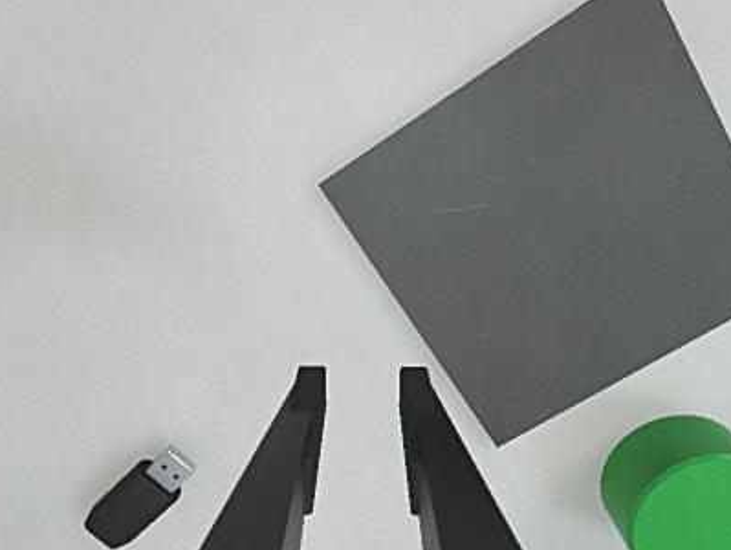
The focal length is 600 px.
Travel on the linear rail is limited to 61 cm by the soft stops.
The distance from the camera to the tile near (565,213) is 18.2 cm.
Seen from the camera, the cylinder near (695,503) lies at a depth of 18.3 cm.
